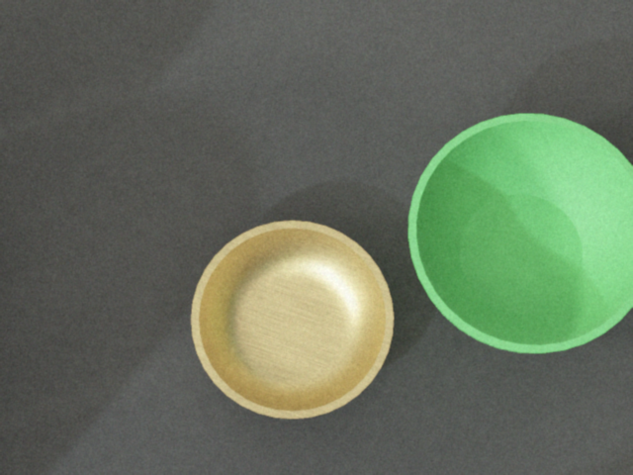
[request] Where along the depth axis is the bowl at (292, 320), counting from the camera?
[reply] 28.2 in.
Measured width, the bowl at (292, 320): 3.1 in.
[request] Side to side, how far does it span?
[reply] 3.1 in.
